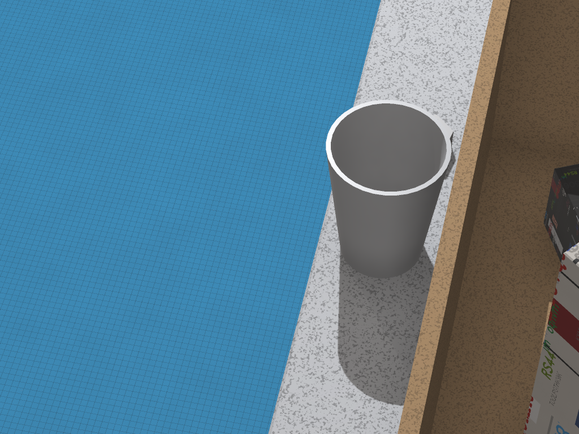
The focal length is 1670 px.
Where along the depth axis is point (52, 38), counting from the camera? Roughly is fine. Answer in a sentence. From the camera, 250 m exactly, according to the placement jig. It looks closer to 250 cm, so I'd double-check that 250 m.
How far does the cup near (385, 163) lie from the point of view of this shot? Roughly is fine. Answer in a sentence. I'd estimate 109 cm.
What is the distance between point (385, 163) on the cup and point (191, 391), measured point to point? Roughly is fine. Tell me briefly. About 107 cm apart.
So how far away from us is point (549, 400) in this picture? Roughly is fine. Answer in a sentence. Its depth is about 94 cm.
